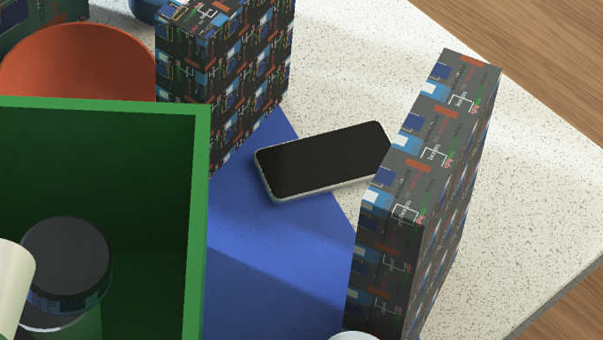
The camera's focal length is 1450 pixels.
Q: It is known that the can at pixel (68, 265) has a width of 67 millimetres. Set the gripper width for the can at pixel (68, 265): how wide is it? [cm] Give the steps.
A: Real size ≈ 6.7 cm (given)
No estimate is needed, so the answer is 6.7 cm.
